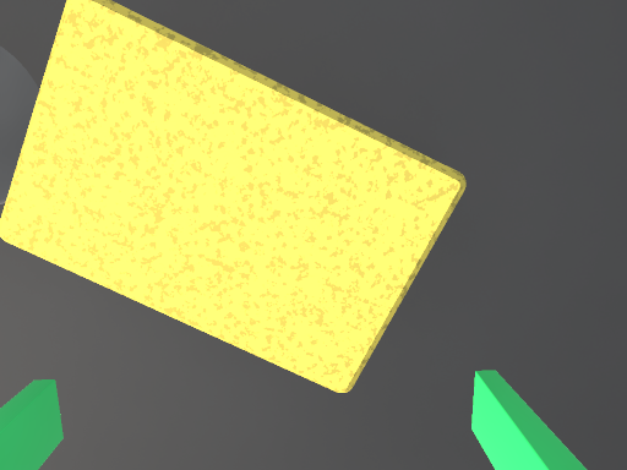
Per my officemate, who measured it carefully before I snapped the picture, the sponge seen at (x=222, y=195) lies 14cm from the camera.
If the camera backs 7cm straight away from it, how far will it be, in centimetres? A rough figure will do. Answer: That would be 21cm.
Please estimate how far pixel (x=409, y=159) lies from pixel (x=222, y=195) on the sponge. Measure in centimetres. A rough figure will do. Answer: 6cm
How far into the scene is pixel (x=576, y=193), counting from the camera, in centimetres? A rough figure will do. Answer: That's 18cm.
